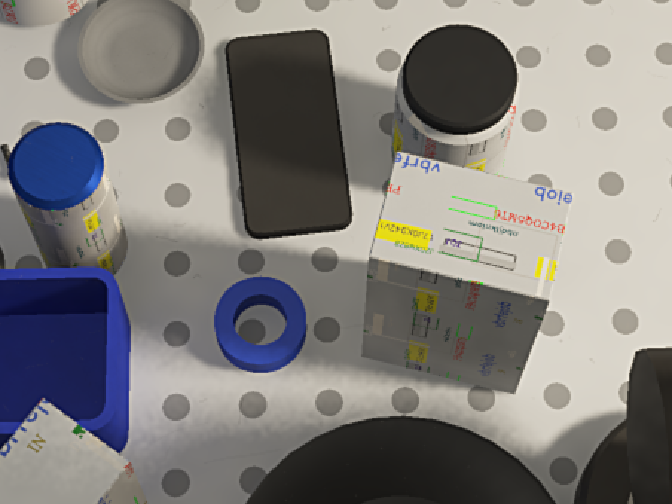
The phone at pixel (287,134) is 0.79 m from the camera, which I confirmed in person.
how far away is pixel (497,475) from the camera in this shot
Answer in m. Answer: 0.73 m
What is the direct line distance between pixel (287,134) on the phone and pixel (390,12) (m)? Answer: 0.083 m
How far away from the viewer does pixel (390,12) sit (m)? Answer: 0.82 m
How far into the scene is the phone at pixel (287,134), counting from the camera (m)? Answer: 0.79 m
